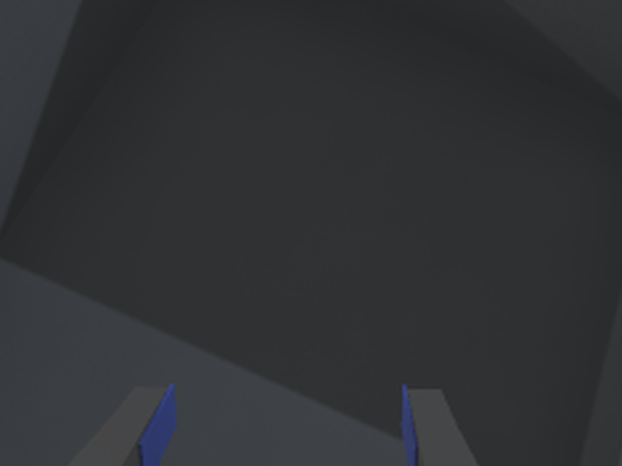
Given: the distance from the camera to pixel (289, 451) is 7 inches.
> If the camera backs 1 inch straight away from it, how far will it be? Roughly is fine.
8 inches
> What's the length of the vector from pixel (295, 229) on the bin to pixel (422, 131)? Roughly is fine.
about 2 inches
